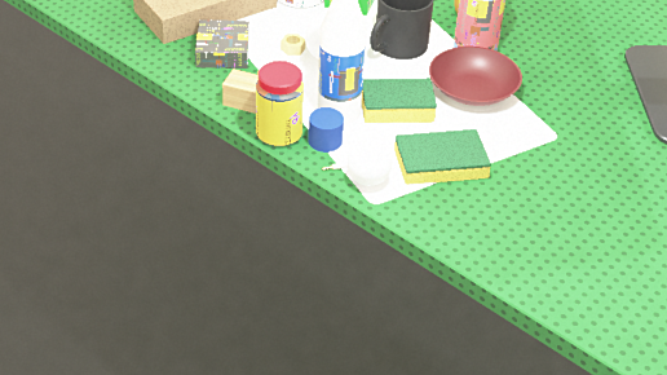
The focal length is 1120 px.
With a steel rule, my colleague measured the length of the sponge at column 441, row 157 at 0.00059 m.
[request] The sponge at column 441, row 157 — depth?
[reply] 1.42 m
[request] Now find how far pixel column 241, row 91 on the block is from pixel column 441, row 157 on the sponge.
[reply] 0.29 m
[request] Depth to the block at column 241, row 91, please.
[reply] 1.5 m
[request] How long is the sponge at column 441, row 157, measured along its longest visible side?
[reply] About 0.12 m, going by the photo. Is 0.00059 m a typo?
